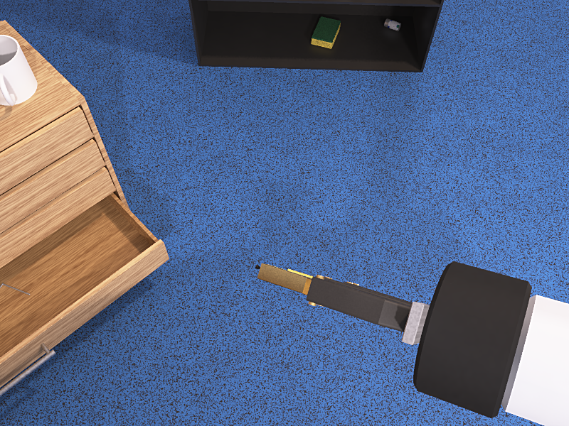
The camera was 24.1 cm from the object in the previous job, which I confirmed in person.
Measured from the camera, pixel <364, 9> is 188.7 cm away.
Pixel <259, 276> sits 33.7 cm from the camera.
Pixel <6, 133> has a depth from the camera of 100.4 cm.
